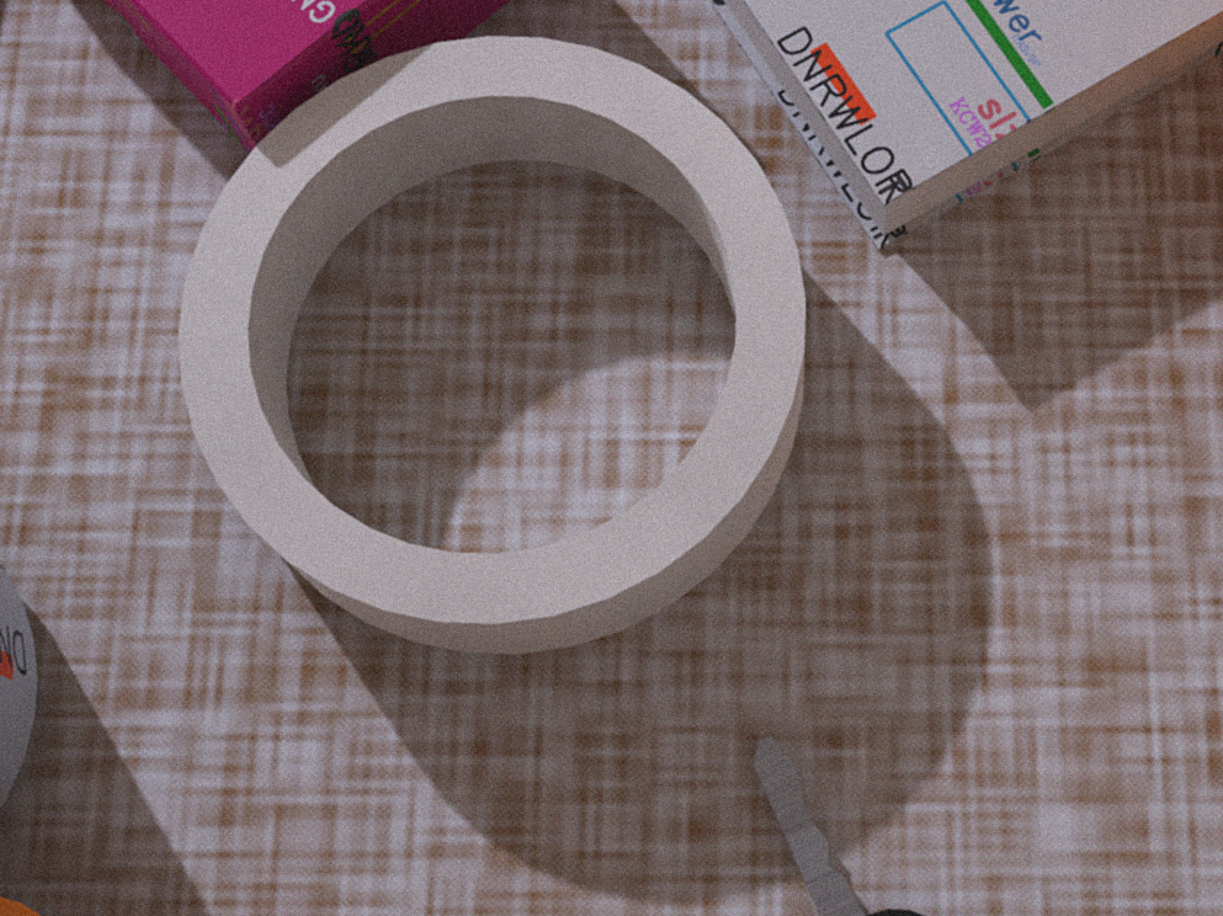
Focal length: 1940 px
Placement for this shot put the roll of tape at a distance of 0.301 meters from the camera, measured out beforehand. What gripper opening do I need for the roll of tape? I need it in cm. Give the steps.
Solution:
Distance = 30.1 cm (from the question)
Opposite edges: (179, 344), (803, 344)
Size in the image = 803 − 179 = 624 px
Actual size = distance × size in the image ÷ focal length = 30.1 × 624 ÷ 1940 = 9.7 cm
